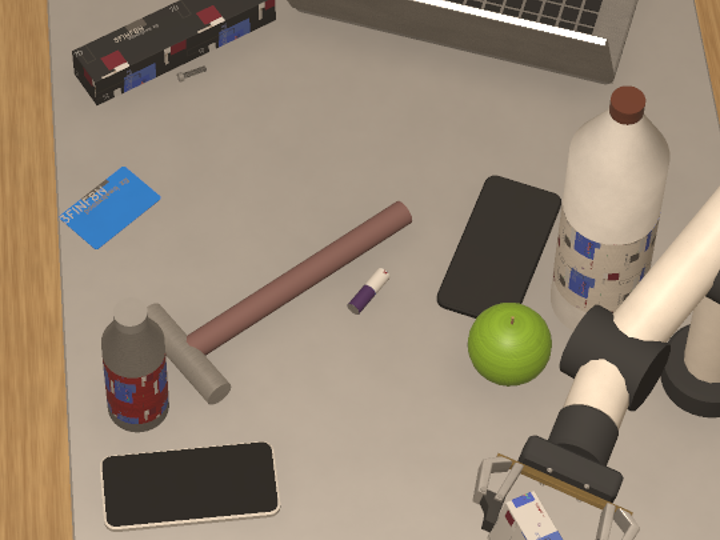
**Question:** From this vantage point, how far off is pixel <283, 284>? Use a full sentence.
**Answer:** The camera depth at pixel <283, 284> is 9 feet.

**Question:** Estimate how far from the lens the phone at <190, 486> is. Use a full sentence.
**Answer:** The phone at <190, 486> is at a depth of 8.6 feet.

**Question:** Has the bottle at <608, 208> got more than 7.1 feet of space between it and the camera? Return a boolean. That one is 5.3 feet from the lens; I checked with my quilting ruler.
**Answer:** false

